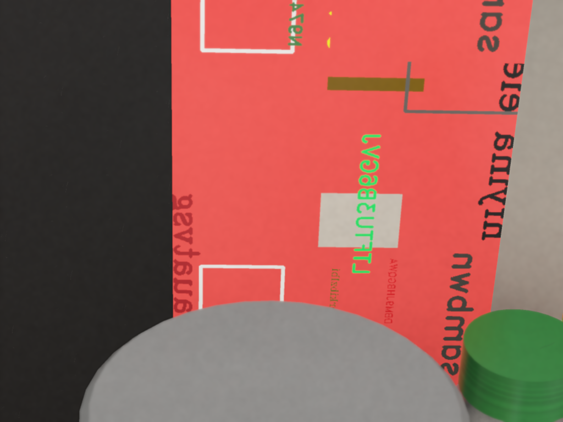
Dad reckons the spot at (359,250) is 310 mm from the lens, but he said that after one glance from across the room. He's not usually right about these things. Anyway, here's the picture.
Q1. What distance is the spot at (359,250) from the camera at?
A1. 422 mm.

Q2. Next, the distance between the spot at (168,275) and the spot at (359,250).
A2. About 758 mm.

